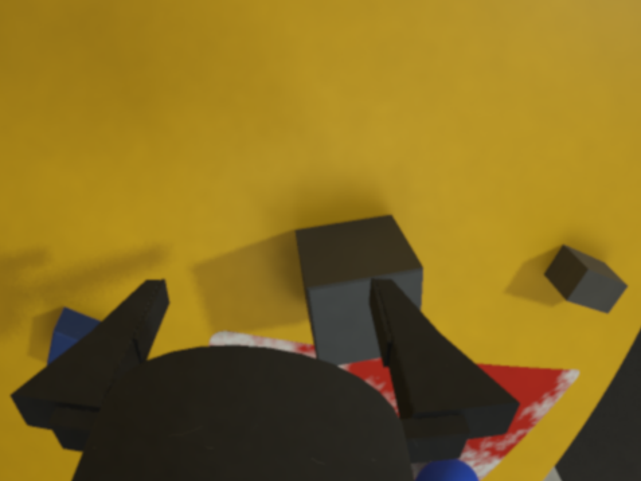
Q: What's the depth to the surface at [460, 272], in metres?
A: 0.227 m.
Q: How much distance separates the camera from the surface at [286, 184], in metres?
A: 0.187 m.
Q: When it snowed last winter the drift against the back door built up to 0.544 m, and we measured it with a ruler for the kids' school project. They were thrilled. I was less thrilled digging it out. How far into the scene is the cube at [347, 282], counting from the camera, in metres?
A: 0.162 m.
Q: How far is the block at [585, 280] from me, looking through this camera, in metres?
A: 0.211 m.
